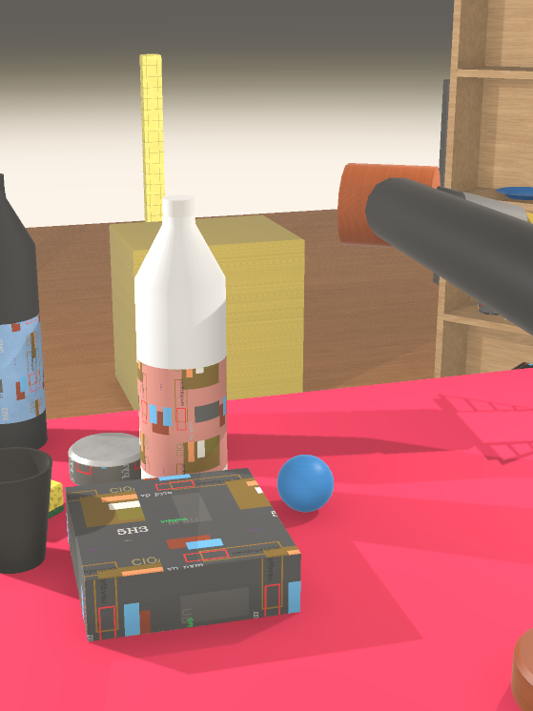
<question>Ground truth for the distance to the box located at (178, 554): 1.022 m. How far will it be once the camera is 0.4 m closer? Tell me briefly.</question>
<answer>That would be 0.622 m.</answer>
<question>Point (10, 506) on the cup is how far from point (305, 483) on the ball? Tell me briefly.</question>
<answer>Straight line: 0.337 m.</answer>
